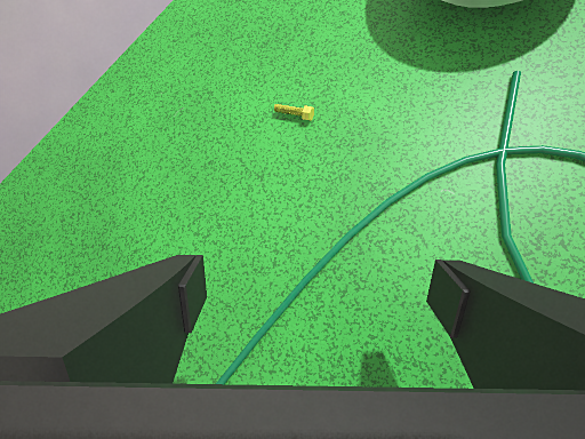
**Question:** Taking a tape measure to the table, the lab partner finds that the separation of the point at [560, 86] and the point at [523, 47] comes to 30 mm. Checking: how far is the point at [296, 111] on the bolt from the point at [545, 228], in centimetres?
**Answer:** about 14cm

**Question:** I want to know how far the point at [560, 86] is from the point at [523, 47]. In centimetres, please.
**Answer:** 3cm

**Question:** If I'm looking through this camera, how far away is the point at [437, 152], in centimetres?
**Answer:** about 16.1cm

